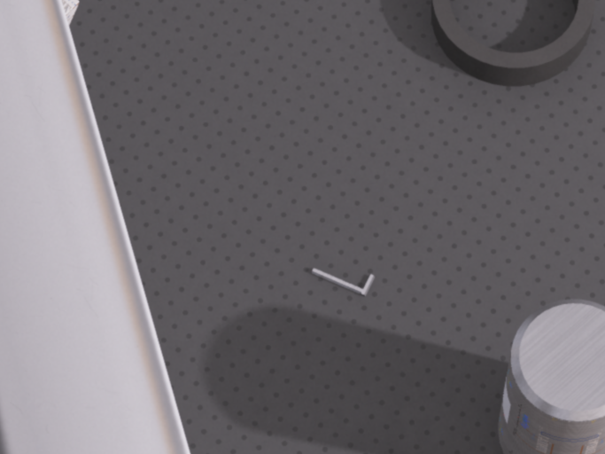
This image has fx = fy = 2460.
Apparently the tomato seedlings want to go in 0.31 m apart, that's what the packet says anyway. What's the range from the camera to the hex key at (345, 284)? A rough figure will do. roughly 1.4 m
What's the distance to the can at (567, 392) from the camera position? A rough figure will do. roughly 1.2 m
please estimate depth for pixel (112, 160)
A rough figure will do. roughly 1.4 m
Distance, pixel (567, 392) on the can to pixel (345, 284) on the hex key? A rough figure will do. roughly 0.2 m
